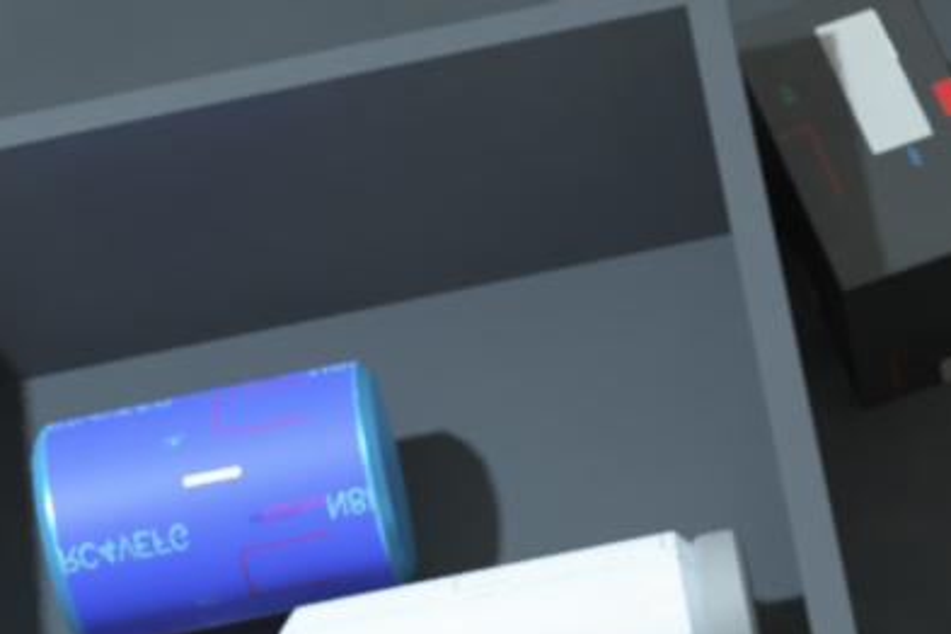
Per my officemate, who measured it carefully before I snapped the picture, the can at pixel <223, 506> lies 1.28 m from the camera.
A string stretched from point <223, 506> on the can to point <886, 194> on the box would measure 0.2 m.
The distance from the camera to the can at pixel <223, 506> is 1.28 m.
